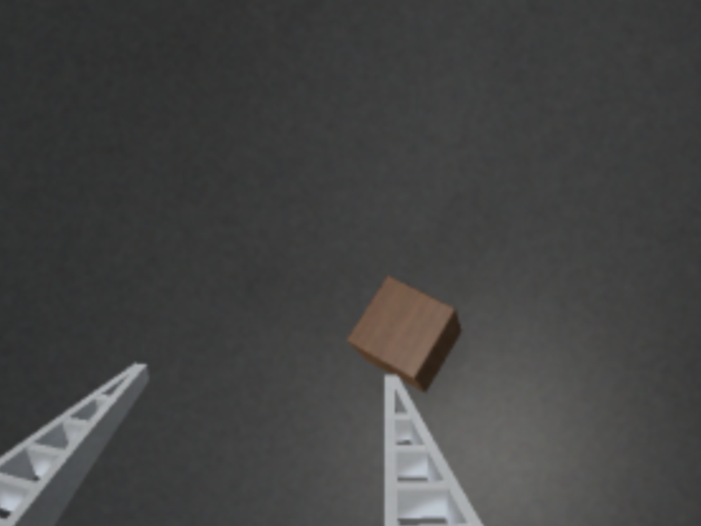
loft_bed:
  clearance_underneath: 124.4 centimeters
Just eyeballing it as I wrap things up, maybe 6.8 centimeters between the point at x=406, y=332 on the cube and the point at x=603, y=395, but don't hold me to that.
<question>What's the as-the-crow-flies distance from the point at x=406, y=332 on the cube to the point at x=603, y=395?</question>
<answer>It's about 7.5 centimeters.</answer>
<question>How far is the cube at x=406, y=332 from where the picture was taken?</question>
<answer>17.7 centimeters, roughly.</answer>
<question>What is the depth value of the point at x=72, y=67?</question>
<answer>It's 35.5 centimeters away.</answer>
